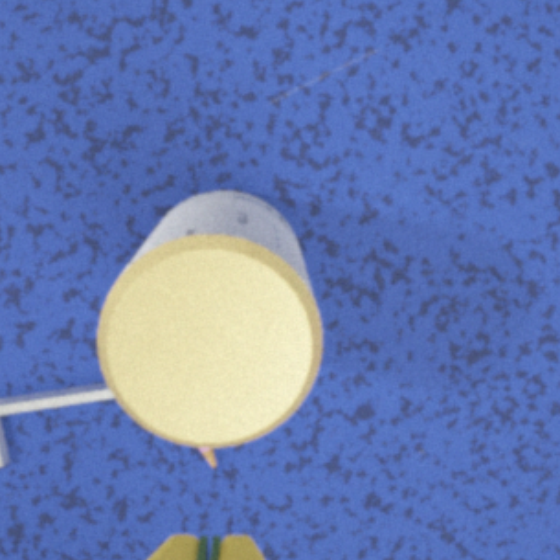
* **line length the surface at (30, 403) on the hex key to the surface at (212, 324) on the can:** 15.8 cm
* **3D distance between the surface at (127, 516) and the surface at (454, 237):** 21.9 cm
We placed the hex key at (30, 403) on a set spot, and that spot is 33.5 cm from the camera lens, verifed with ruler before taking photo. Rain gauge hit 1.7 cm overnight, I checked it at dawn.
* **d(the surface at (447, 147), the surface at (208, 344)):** 16.3 cm
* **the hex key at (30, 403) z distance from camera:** 33.5 cm
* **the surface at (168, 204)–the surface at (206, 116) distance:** 4.6 cm
